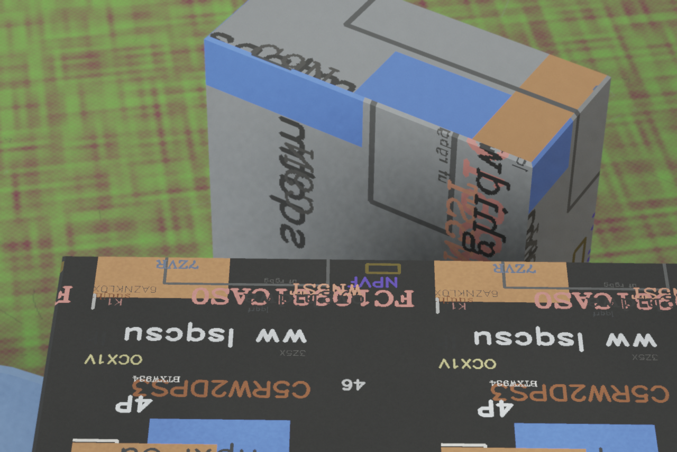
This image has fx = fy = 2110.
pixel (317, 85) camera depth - 0.51 metres
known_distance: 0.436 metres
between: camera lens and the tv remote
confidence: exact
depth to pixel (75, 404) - 0.383 metres
